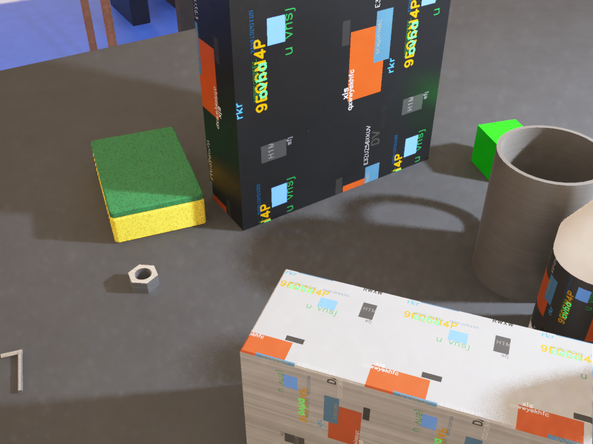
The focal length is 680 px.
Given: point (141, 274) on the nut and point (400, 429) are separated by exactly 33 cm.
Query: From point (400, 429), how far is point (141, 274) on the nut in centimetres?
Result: 33 cm
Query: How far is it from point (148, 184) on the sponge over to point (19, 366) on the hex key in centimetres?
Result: 22.8 cm
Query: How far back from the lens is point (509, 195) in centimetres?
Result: 58.1 cm
